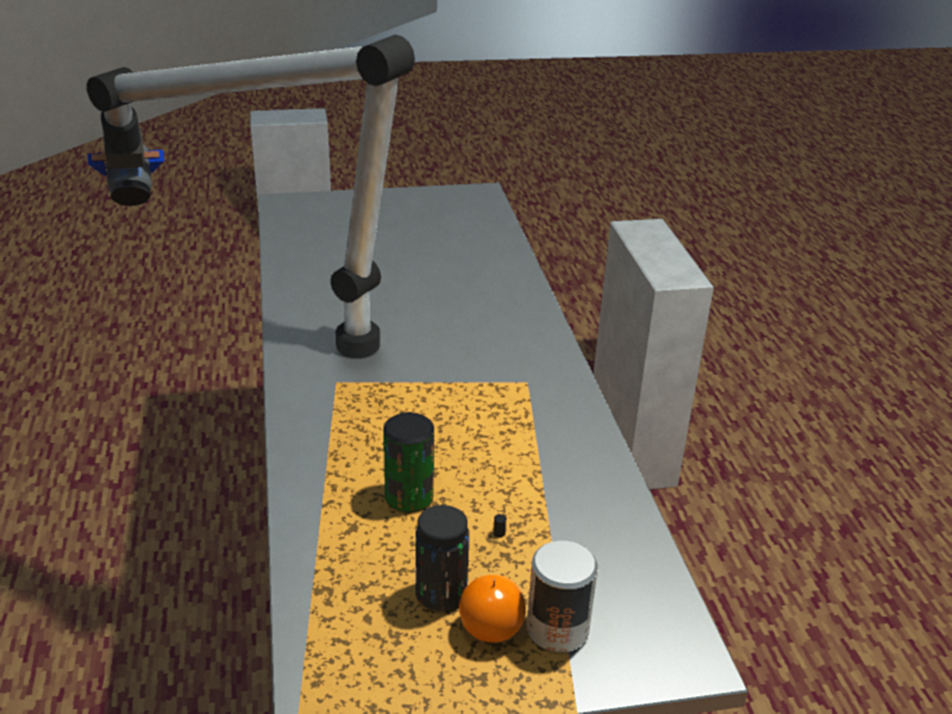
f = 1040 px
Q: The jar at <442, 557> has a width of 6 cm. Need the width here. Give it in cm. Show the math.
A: Real span = 6.0 cm (from the question)
There's nothing to calculate: the width is 6.0 cm.
